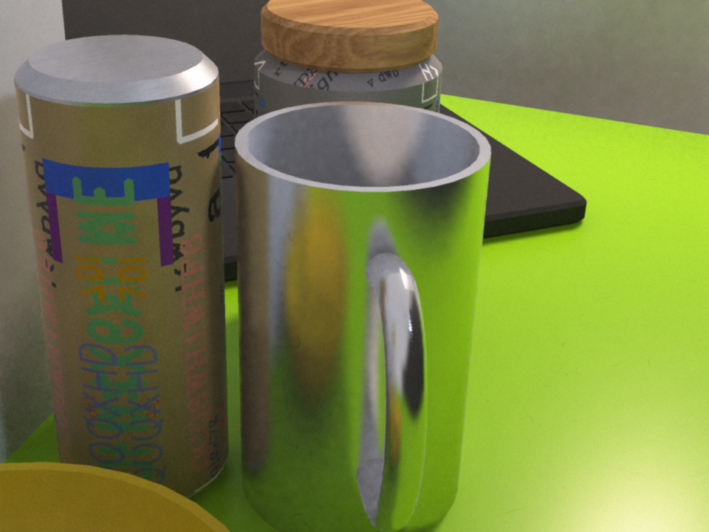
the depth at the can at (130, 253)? approx. 11 inches
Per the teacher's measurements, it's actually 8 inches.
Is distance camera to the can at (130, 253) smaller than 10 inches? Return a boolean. true
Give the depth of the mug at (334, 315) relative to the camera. approx. 8 inches
